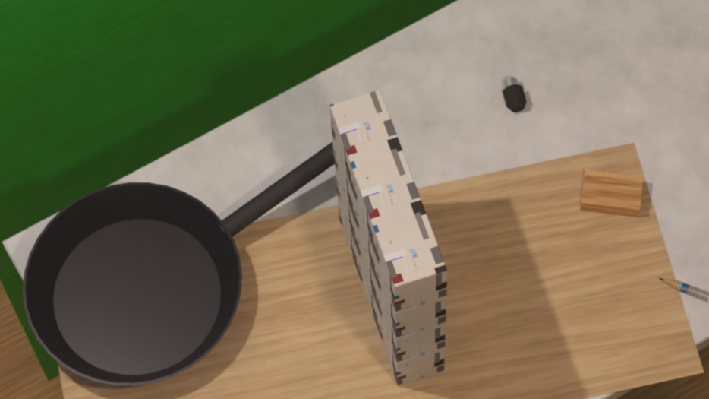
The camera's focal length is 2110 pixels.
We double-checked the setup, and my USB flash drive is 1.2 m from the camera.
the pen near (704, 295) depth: 2.3 m
